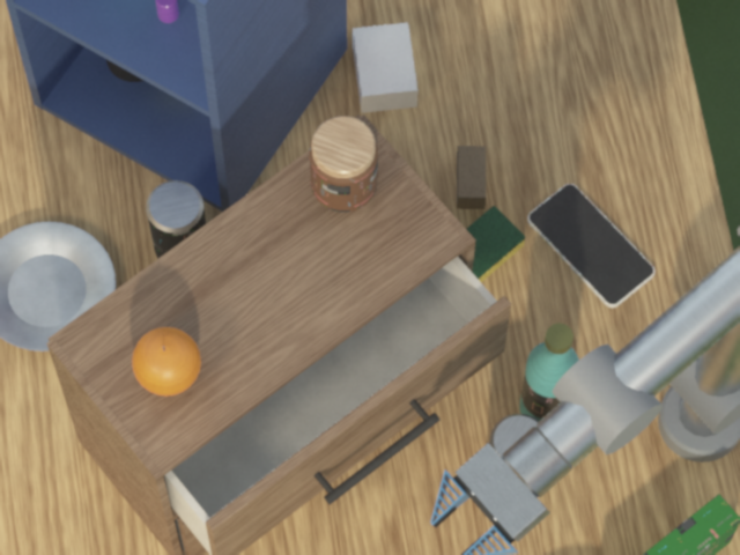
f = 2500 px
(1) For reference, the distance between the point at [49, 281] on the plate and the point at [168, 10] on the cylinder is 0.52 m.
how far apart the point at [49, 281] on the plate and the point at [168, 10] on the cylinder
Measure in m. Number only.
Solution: 0.52
